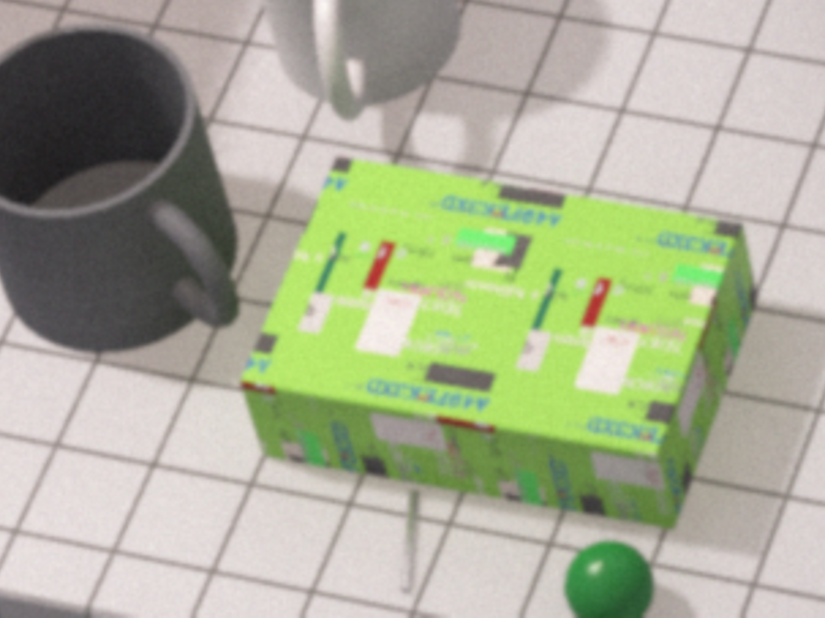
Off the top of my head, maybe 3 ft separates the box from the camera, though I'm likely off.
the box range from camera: 7 ft.
